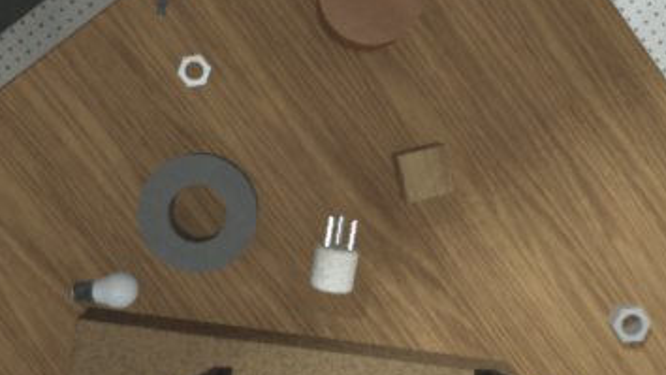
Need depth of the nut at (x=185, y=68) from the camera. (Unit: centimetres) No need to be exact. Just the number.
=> 37
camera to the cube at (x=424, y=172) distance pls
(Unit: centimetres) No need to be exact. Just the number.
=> 37
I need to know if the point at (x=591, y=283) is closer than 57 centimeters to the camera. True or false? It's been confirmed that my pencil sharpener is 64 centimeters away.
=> true
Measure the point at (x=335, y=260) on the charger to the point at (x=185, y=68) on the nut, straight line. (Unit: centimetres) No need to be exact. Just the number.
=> 13
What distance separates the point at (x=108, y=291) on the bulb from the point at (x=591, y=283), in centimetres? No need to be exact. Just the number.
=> 28
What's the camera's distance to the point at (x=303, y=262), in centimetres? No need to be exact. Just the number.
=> 39
